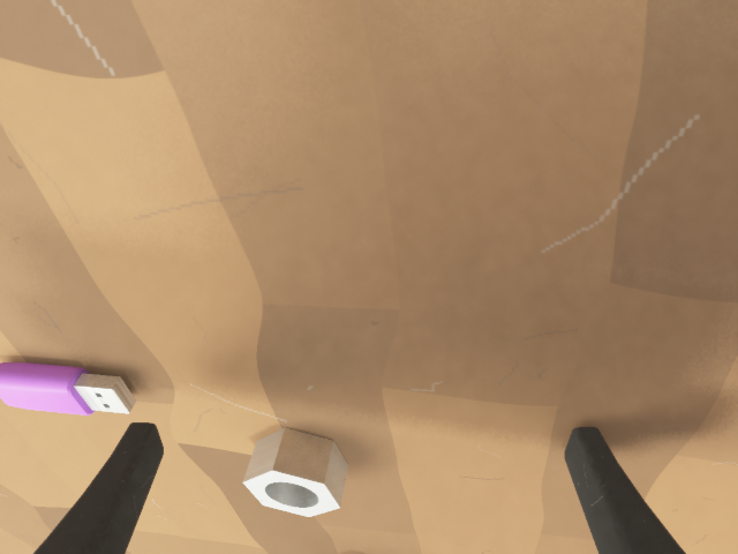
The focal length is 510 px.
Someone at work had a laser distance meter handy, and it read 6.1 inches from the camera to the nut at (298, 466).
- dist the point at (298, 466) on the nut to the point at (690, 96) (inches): 5.3
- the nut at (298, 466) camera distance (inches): 6.1
